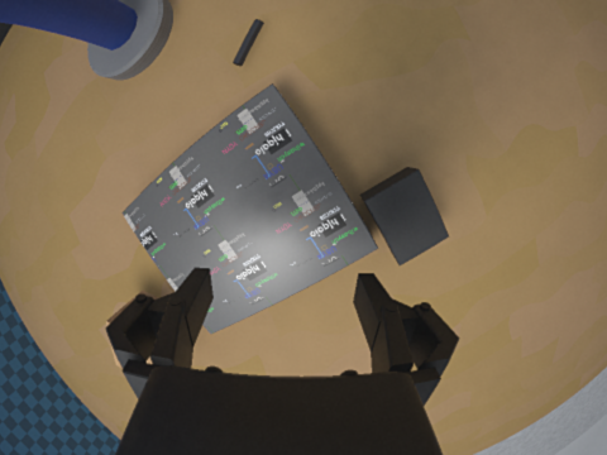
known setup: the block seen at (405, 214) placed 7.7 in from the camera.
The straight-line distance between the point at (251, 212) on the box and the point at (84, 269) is 11.2 in.
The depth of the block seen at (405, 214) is 7.7 in.
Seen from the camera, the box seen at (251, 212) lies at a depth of 8.2 in.
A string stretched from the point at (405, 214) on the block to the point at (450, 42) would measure 6.7 in.
